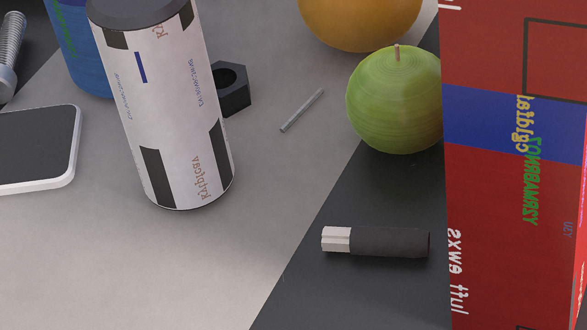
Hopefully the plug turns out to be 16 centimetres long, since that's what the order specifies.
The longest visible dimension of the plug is 6 centimetres.
